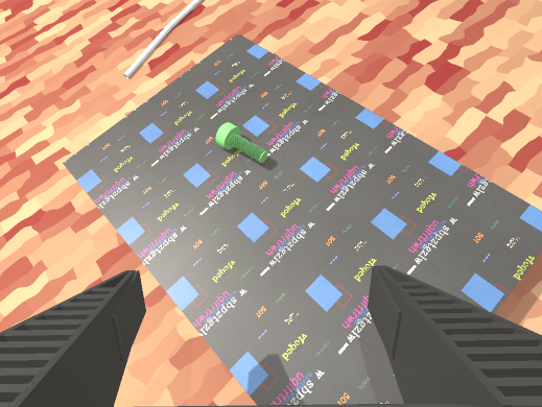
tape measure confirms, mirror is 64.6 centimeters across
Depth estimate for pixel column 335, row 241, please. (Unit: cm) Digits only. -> 18.5
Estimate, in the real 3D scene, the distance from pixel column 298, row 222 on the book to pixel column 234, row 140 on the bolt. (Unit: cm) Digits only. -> 6.2
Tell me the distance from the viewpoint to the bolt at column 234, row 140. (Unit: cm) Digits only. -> 20.8
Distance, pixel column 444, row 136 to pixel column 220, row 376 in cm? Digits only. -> 20
